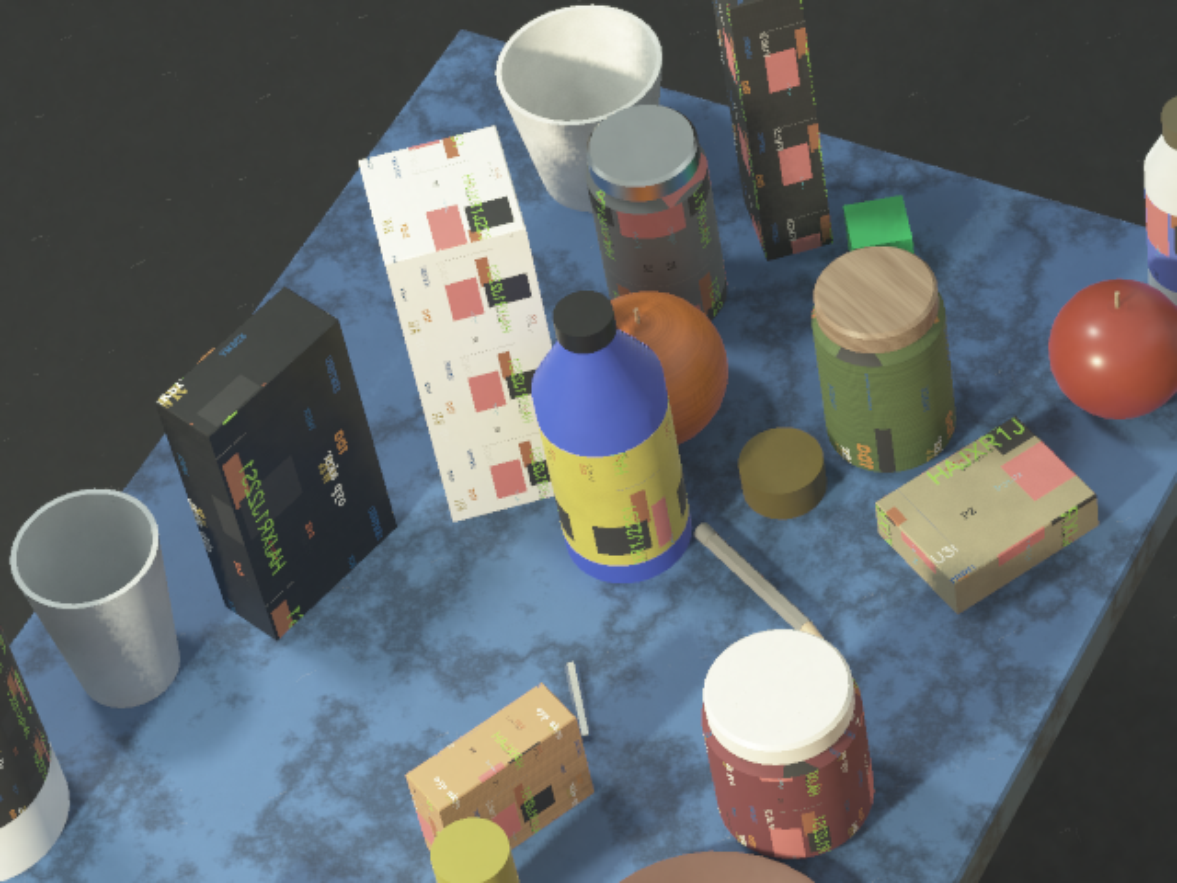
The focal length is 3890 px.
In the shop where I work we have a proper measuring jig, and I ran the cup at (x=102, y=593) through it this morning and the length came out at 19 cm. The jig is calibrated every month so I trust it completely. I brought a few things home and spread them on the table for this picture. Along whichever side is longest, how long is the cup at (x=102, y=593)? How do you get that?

True span: about 19.0 cm (from the question)
Answer: 19.0 cm
